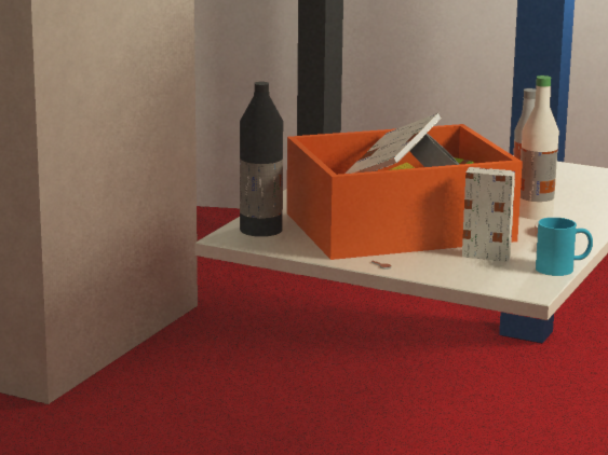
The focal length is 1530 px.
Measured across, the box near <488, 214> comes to 0.3 ft.
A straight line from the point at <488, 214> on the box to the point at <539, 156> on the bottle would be 0.9 ft long.
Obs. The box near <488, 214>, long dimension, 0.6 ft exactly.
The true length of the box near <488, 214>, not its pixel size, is 0.6 ft.
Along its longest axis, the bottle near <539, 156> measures 1 ft.
